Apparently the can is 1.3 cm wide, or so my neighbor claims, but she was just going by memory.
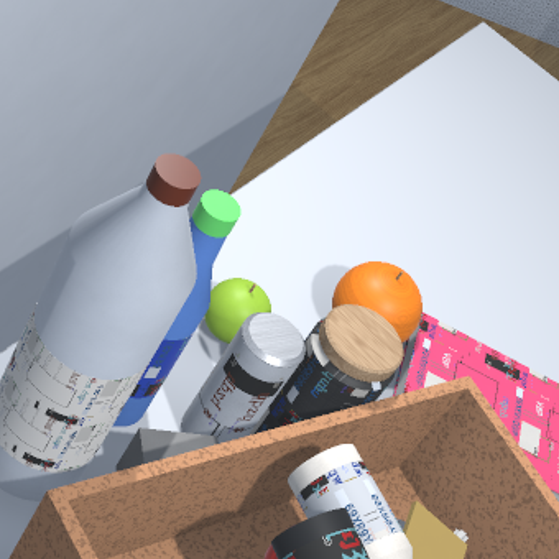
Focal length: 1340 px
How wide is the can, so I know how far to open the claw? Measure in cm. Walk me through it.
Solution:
Depth ≈ 103.6 cm
Endpoints: (218, 364), (271, 399)
Apparent span = sqrt((271 - 218)^2 + (399 - 364)^2) = 64 px
Actual span = depth * apparent span / focal length = 103.6 * 64 / 1340 = 4.9 cm
